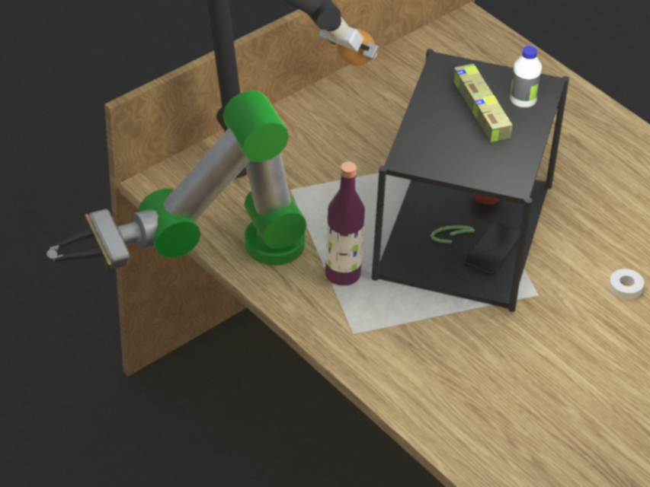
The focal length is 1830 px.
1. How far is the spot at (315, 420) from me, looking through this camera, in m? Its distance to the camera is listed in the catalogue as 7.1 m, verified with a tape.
7.1 m.
